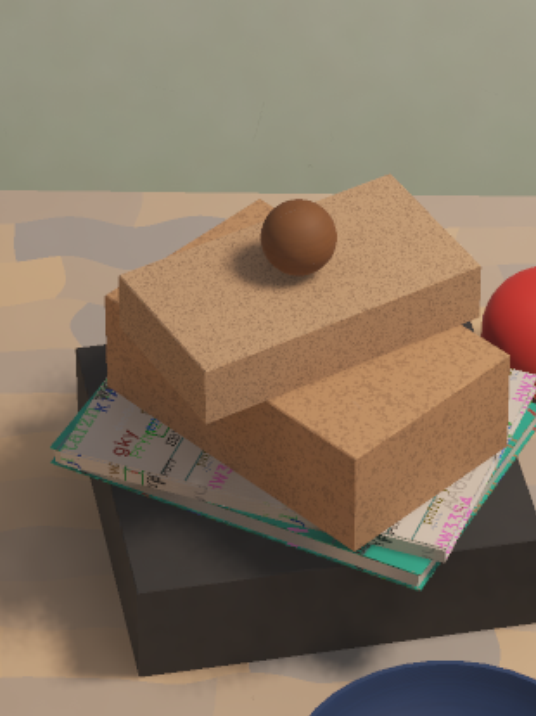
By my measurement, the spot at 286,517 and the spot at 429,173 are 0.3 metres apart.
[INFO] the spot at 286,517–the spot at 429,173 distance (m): 0.3
